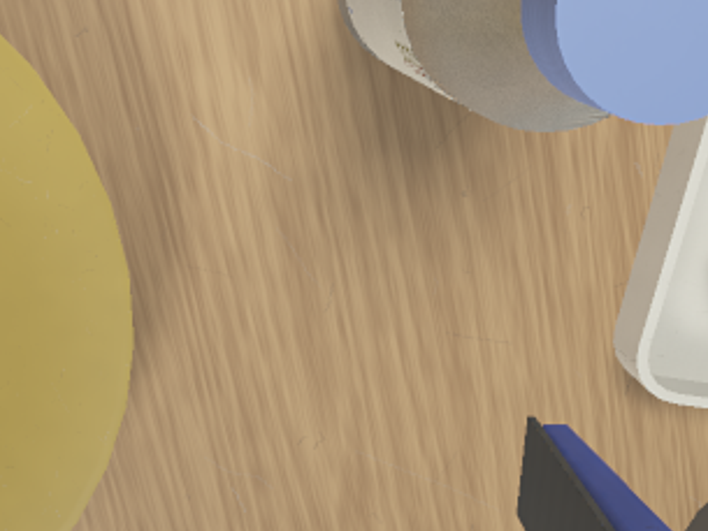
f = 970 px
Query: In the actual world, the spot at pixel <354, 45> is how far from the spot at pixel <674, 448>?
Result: 5.9 in
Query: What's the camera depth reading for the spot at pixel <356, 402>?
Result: 11 in
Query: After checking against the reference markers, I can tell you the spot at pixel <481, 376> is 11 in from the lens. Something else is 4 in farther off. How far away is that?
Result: 15 in
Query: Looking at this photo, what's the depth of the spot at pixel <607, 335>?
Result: 11.1 in
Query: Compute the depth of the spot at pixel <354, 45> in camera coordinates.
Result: 9.6 in
